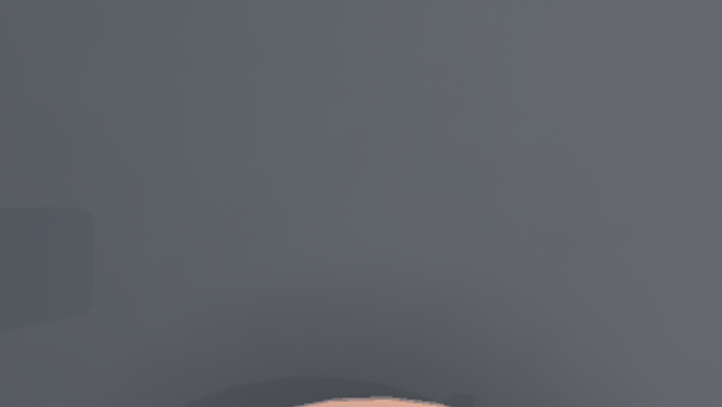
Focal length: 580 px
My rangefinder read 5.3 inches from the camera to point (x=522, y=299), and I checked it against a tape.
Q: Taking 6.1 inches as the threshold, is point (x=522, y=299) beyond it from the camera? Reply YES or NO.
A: NO
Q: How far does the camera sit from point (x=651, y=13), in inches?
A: Around 4.6 inches
